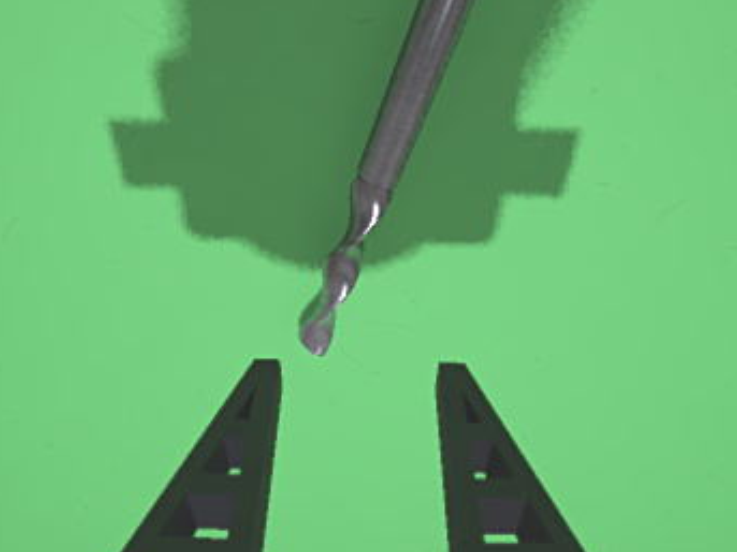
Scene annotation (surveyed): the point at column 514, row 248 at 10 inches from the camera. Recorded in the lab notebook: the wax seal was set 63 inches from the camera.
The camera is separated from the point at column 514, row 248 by 10 inches.
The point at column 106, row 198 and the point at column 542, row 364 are 7.8 inches apart.
